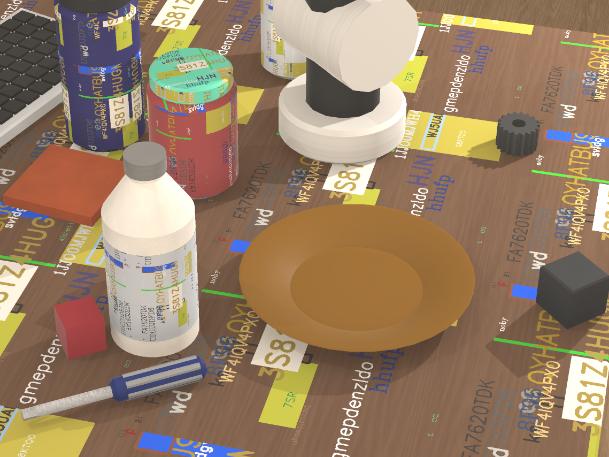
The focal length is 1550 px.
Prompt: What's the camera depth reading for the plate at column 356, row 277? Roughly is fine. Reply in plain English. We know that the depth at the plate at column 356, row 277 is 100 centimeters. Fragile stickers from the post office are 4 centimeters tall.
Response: The camera is 100 centimeters from the plate at column 356, row 277.

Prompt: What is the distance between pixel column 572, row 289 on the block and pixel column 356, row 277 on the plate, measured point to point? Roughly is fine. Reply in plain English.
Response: I get 14 centimeters.

